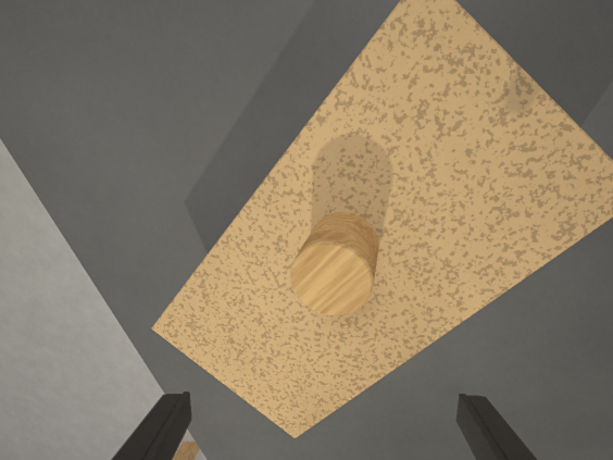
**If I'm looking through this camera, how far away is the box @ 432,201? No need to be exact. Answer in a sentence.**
Relative to the camera, the box @ 432,201 sits at a depth of 16 cm.

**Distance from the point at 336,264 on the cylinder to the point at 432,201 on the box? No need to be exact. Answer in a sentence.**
As the crow flies, the point at 432,201 on the box to the point at 336,264 on the cylinder is 6 cm.

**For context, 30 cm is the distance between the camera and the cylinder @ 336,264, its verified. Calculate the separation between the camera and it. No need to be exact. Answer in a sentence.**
The cylinder @ 336,264 is at a depth of 30 cm.

